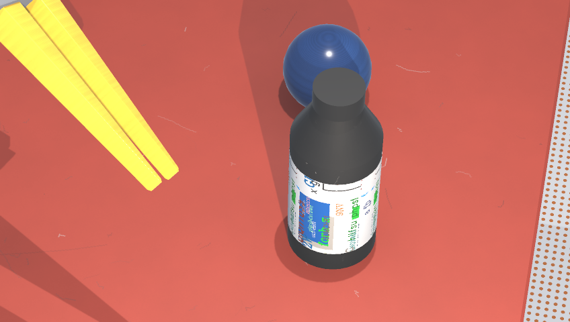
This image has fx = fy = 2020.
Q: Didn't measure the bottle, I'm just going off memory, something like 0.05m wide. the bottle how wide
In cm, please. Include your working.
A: Distance ≈ 117.0 cm
Opposite edges: (289, 165), (380, 171)
Size in pixels = √((380 − 289)² + (171 − 165)²) = 91 px
Physical size = distance × size in pixels / focal length = 117.0 × 91 / 2020 = 5.3 cm
